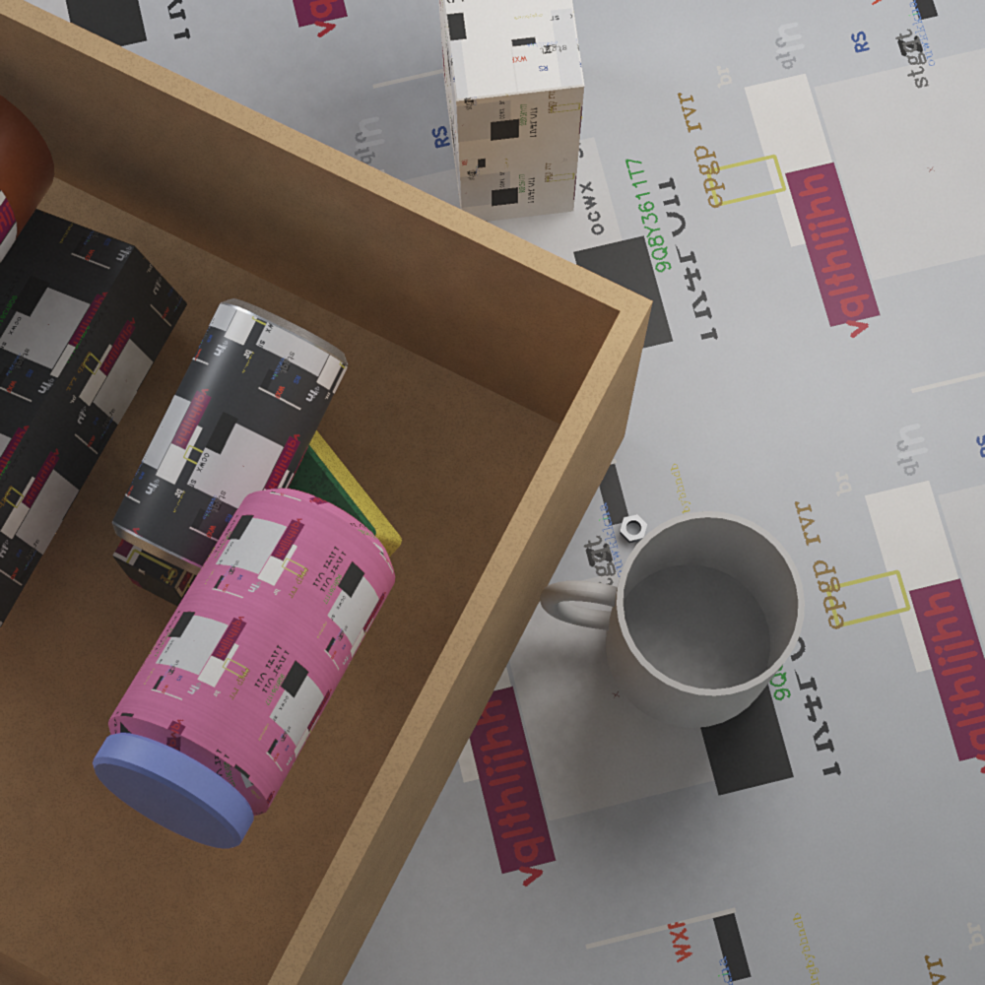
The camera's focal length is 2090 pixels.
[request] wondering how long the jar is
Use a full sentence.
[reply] The overall length of the jar works out to 156 mm.
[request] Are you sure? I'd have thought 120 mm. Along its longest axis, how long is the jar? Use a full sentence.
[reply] The longest visible dimension of the jar is 156 mm.
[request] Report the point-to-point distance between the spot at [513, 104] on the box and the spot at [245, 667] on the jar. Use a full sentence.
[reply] In the real scene, the spot at [513, 104] on the box and the spot at [245, 667] on the jar are separated by 322 mm, point to point.
